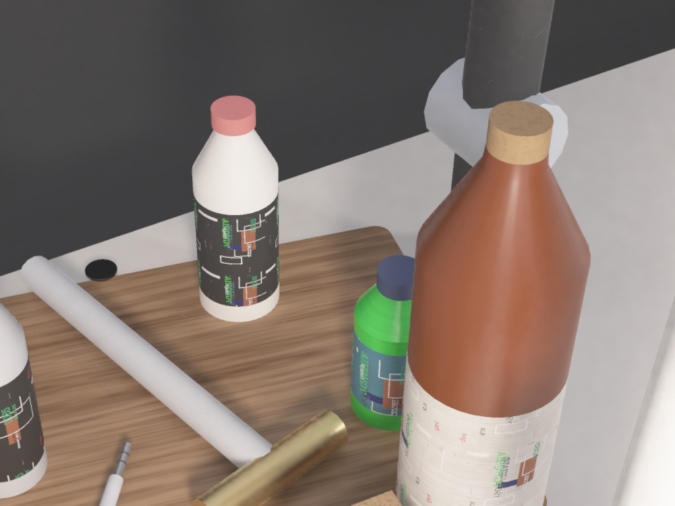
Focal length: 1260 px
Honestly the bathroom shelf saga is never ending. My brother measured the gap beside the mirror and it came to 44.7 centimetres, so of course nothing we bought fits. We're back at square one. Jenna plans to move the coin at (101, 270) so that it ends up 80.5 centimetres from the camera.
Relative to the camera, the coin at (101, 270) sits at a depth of 96.9 centimetres.
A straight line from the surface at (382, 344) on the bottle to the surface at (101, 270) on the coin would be 27.2 centimetres long.
